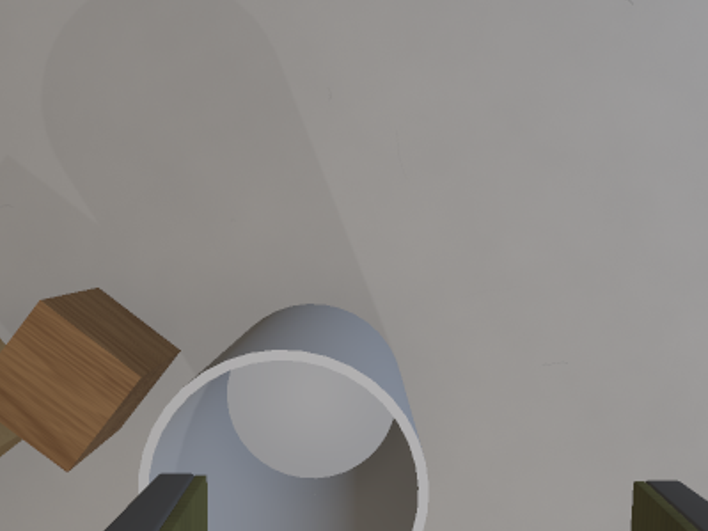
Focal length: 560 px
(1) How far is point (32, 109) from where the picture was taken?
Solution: 25.5 centimetres
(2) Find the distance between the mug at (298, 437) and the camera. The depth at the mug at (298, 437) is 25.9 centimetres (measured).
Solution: 25.9 centimetres
